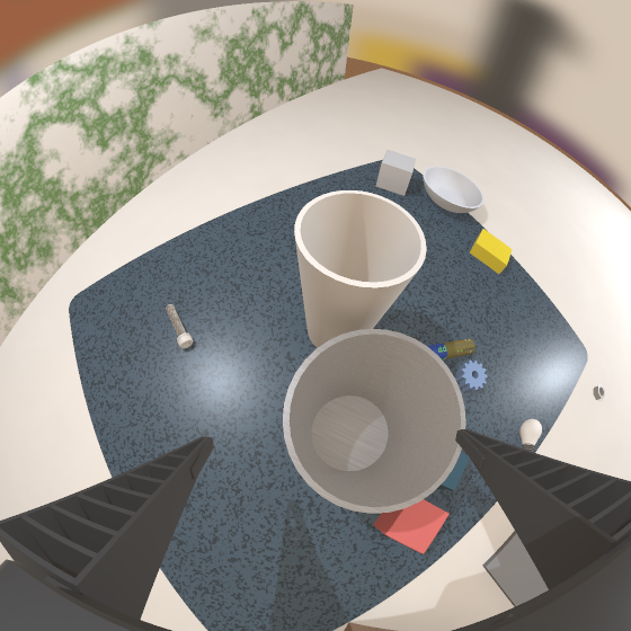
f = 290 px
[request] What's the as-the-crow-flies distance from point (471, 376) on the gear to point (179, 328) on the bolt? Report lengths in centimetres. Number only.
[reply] 24.8
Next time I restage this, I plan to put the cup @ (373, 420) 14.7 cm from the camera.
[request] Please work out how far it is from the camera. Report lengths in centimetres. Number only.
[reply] 20.6
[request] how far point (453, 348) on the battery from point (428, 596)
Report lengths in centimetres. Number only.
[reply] 21.3
